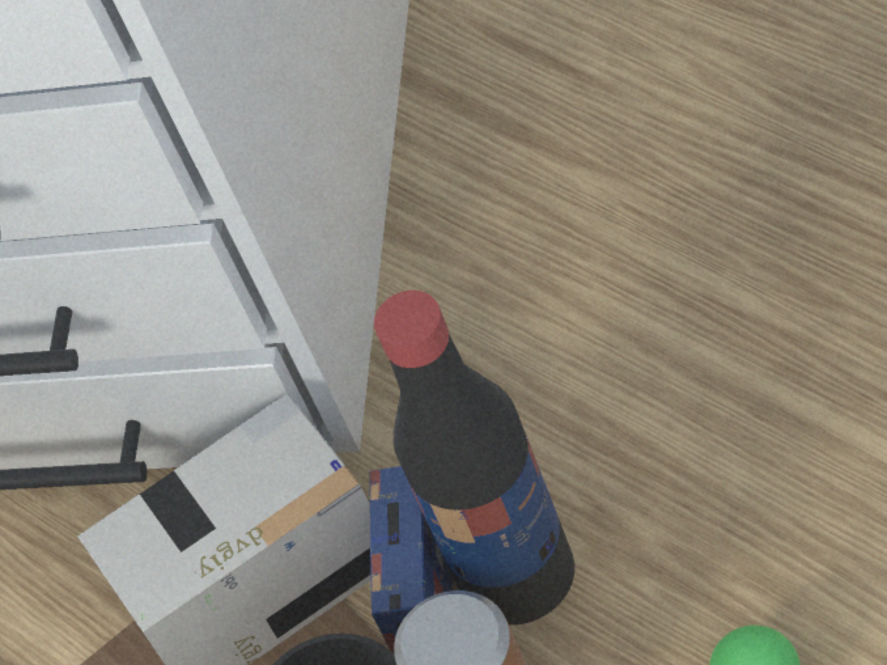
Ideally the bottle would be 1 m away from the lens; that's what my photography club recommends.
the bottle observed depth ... 1.25 m
